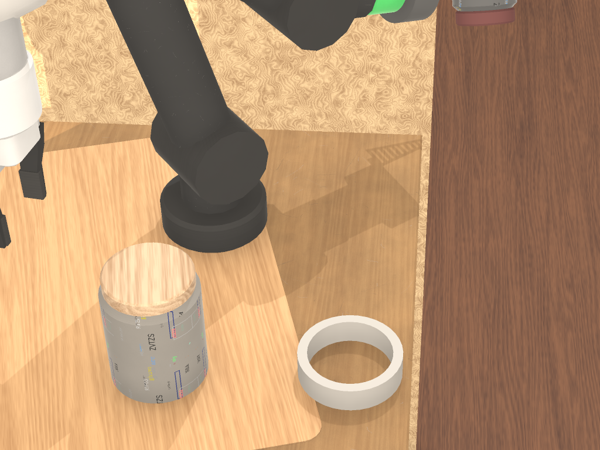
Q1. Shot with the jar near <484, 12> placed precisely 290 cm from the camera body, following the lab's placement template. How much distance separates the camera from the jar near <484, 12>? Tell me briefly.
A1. 290 cm.

